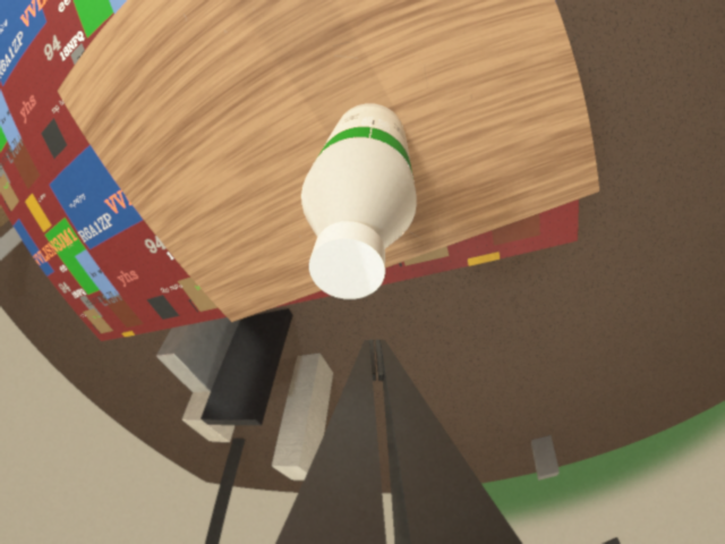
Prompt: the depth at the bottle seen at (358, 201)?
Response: It's about 146 millimetres away.

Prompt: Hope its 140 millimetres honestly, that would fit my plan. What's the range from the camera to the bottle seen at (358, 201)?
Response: It's about 146 millimetres away.

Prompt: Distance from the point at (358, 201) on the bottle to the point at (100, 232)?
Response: Just about 432 millimetres.

